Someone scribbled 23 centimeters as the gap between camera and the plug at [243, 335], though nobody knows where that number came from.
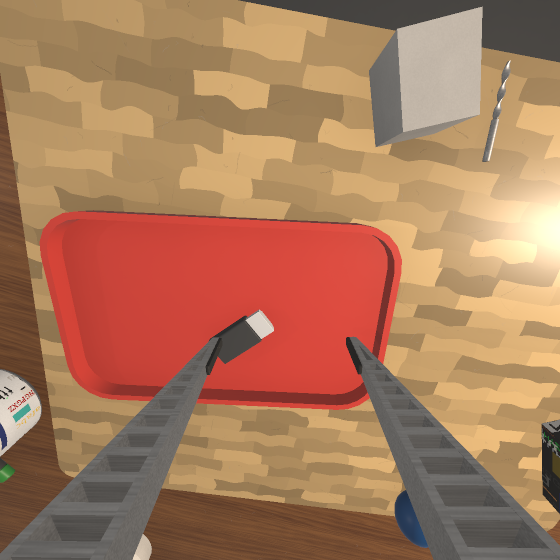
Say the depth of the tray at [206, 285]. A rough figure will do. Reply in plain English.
Approximately 20 centimeters.
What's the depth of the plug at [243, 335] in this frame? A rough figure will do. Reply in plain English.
Roughly 20 centimeters from the viewpoint.
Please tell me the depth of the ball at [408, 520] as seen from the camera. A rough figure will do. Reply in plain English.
Depth: 24 centimeters.
